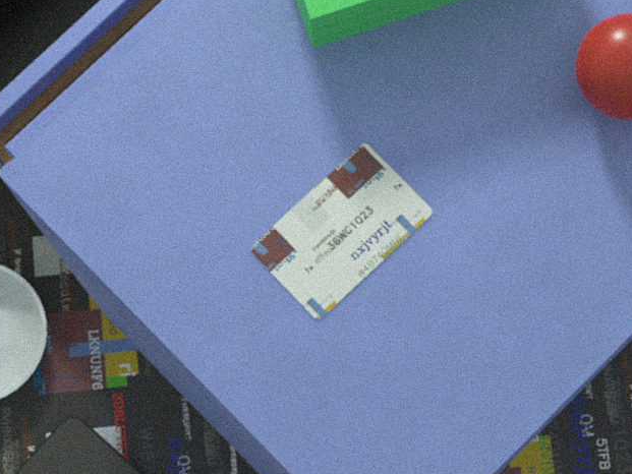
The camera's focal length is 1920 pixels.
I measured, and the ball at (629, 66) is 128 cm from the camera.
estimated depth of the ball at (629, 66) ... 128 cm
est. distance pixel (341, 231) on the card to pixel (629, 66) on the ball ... 23 cm
